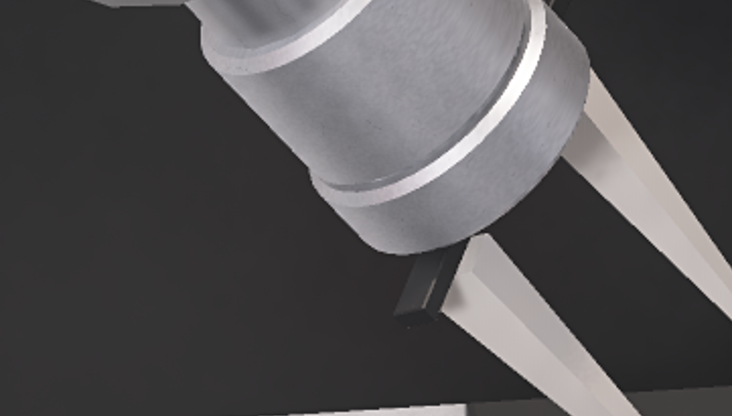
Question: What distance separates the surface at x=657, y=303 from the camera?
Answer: roughly 2.13 m

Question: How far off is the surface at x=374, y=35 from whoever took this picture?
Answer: roughly 1.73 m

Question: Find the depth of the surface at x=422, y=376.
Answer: roughly 2.13 m

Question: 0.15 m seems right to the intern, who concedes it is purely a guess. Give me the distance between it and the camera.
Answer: roughly 2.13 m

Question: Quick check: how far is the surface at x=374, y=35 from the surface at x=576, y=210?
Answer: roughly 0.37 m

